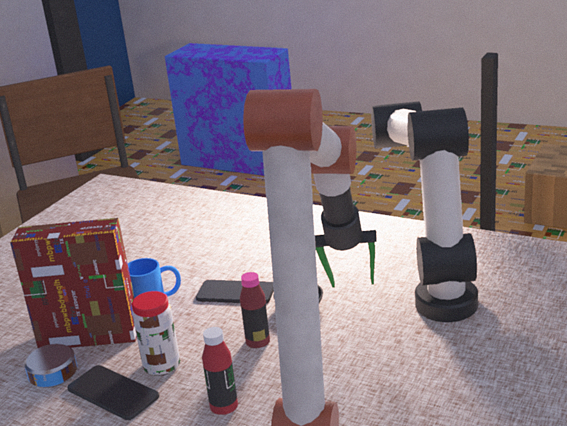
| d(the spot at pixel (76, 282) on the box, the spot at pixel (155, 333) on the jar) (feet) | 0.6 |
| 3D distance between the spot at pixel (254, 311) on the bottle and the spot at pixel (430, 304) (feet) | 1 |
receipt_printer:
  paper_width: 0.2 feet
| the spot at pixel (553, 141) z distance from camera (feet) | 13.9 |
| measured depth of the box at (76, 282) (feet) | 4.9 |
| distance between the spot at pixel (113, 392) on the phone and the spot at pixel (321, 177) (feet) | 1.6 |
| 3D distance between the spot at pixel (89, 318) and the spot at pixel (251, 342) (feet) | 1 |
